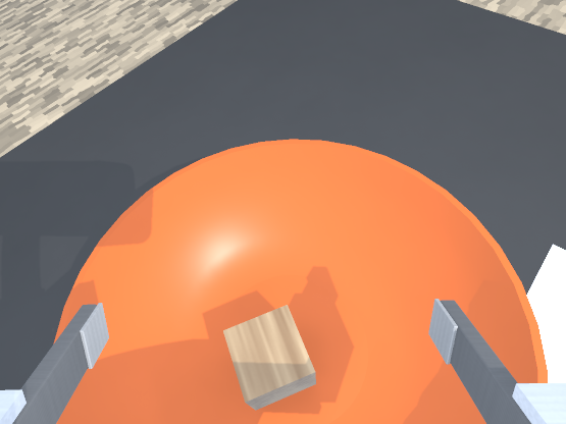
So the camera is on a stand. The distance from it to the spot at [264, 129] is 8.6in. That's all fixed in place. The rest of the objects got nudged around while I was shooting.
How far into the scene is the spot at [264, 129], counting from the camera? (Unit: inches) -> 8.6
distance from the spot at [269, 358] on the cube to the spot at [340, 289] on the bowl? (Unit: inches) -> 1.9
